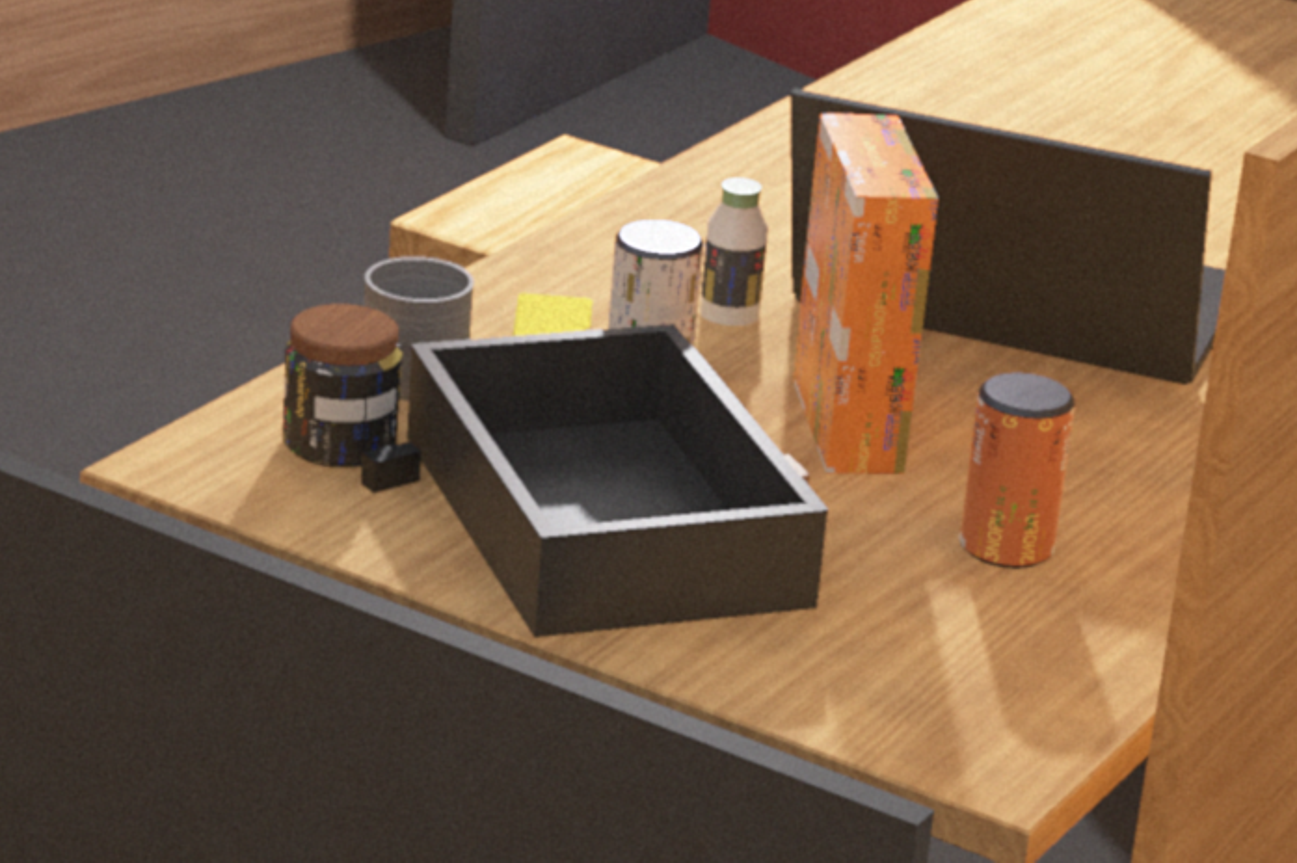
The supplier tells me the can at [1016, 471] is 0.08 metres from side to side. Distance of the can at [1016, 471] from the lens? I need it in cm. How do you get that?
Actual size = 8.0 cm, as given
Endpoints: (969, 464), (1063, 477)
Apparent size = sqrt((1063 - 969)^2 + (477 - 464)^2) = 95 px
Focal length: about 3680 px
Depth = focal length * actual size / apparent size = 3680 * 8.0 / 95 = 309.9 cm
